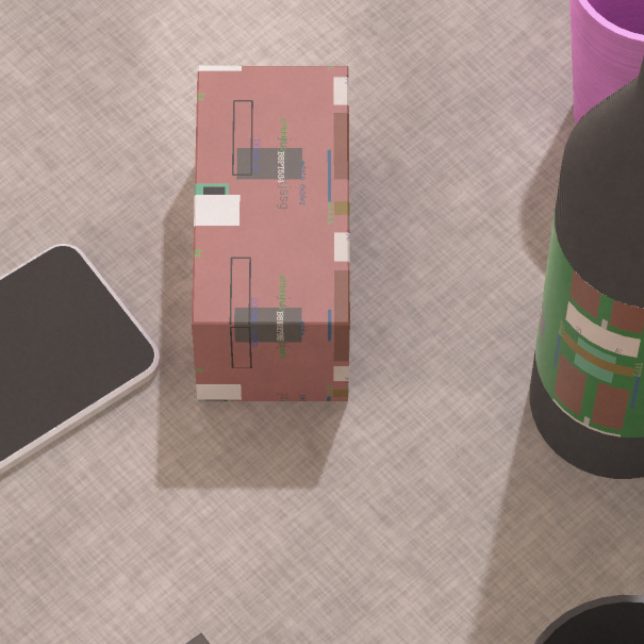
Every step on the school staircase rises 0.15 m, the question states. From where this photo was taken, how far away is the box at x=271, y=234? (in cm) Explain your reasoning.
Actual size ≈ 14.1 cm
Opposite edges: (270, 66), (270, 400)
Apparent size = 400 − 66 = 334 px
Focal length ≈ 2990 px
Distance from the camera = focal length × actual size / apparent size = 2990 × 14.1 / 334 = 126.2 cm
